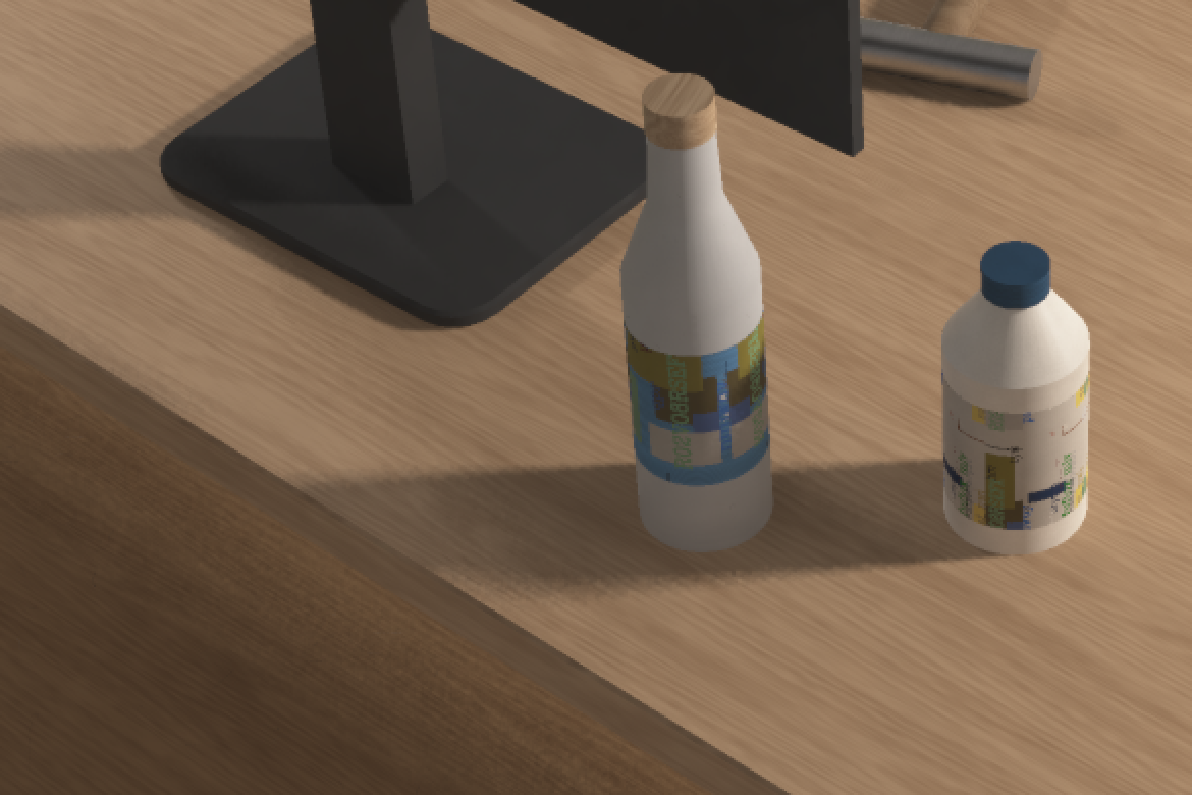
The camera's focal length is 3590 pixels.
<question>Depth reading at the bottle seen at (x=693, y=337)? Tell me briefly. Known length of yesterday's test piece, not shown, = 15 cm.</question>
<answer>Maybe 152 cm.</answer>
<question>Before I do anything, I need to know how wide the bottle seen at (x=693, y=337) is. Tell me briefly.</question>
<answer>That'd be about 6 cm.</answer>
